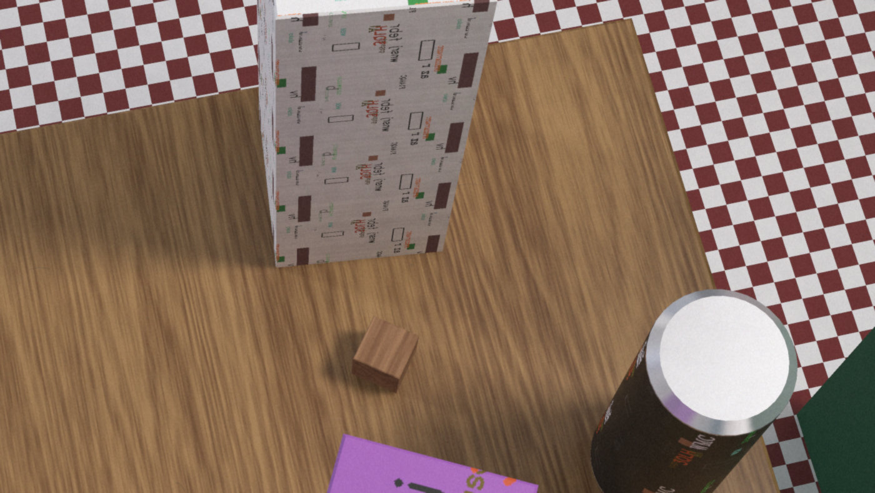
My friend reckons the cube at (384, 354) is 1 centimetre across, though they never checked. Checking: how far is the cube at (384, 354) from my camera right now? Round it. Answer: The cube at (384, 354) sits about 76 centimetres away.
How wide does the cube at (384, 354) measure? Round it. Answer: I'd put it at 2 centimetres.
